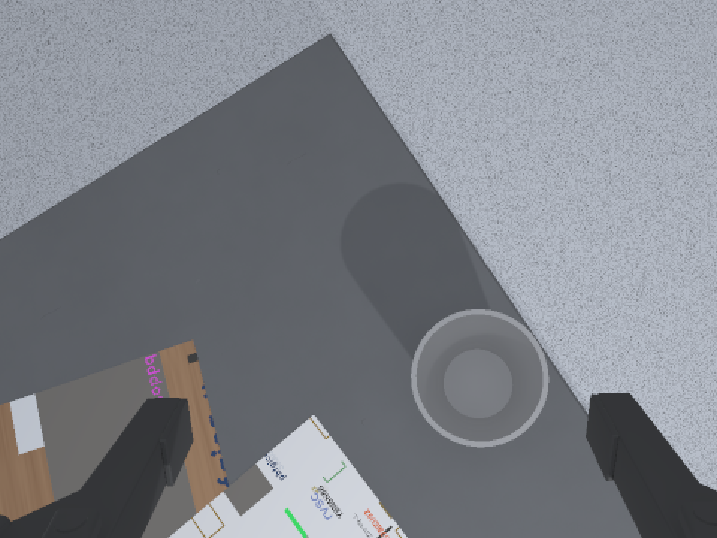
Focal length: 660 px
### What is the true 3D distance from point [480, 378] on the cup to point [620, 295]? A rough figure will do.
About 39 inches

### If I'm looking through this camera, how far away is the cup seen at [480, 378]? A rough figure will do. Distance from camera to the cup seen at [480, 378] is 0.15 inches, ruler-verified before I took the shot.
0.15 inches can't be right. It looks like about 18 inches.

